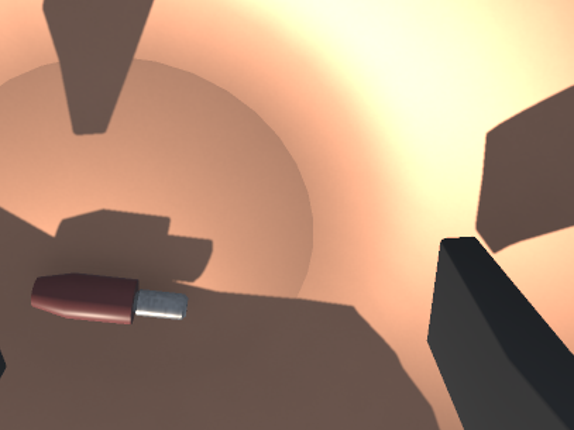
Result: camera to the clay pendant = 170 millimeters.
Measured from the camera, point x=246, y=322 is 122 millimeters away.
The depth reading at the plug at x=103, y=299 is 106 millimeters.
